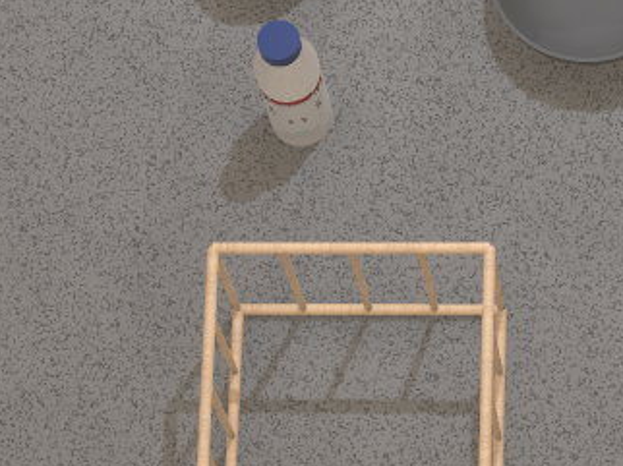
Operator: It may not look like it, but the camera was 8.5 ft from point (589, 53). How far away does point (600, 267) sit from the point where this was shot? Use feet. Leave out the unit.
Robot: 8.4
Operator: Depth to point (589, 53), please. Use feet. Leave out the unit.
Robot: 8.5
